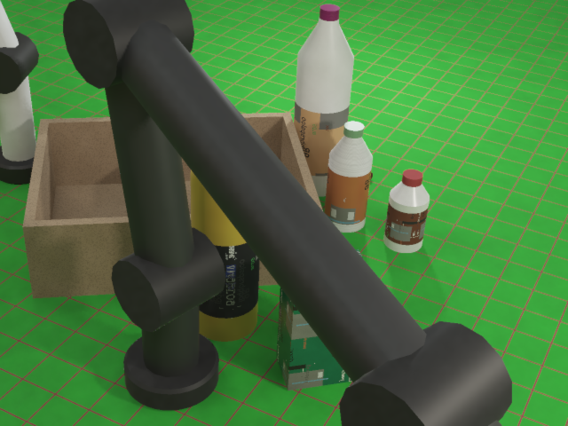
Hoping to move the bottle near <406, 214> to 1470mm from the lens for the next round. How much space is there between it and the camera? 1304mm, roughly.
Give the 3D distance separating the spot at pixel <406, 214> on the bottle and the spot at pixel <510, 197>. Around 277mm.
